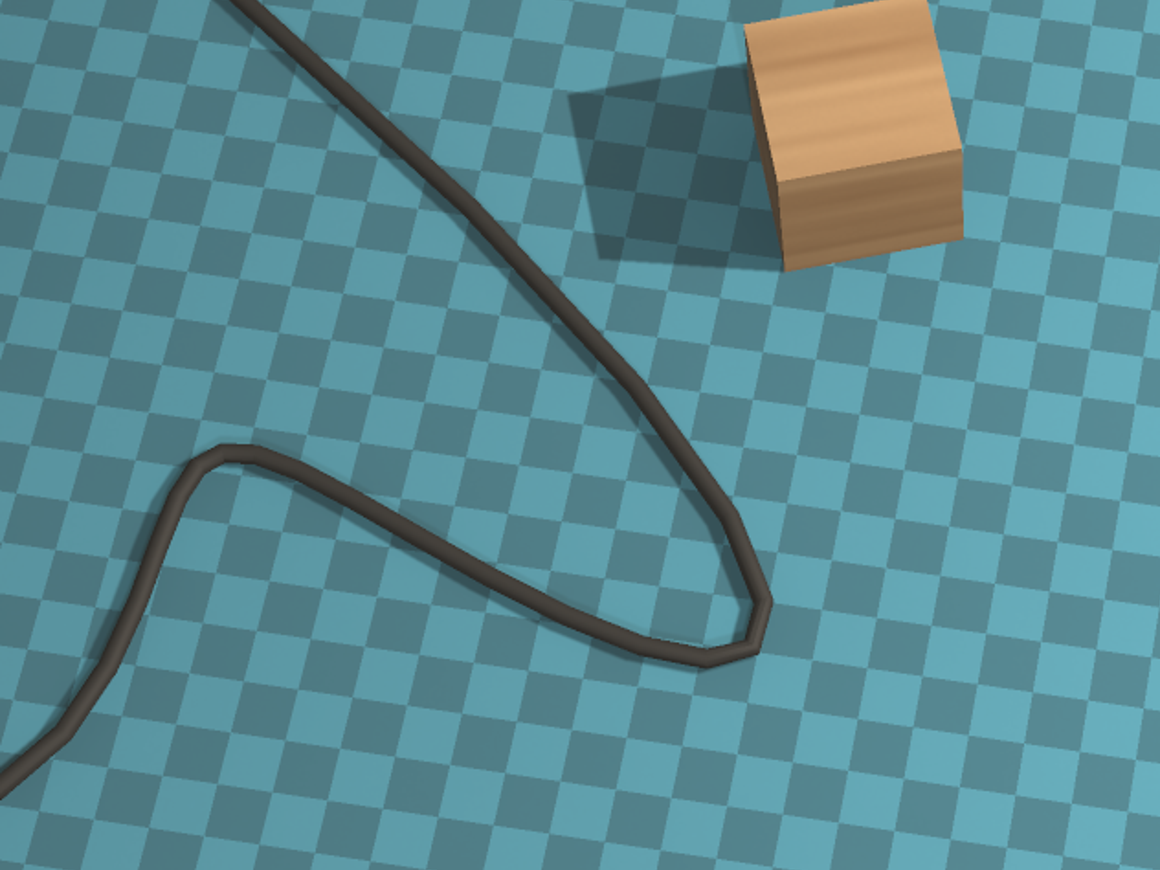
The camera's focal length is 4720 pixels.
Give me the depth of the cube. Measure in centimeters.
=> 71.1 centimeters
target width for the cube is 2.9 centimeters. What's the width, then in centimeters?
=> 3 centimeters
